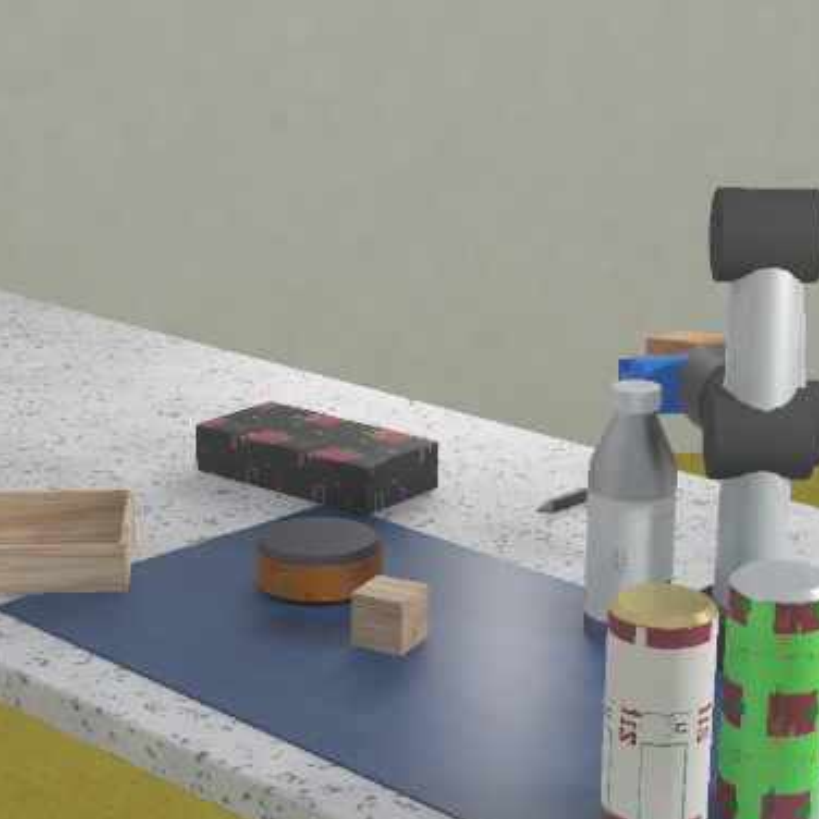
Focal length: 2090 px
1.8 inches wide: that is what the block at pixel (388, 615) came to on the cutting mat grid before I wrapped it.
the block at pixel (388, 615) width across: 1.8 inches
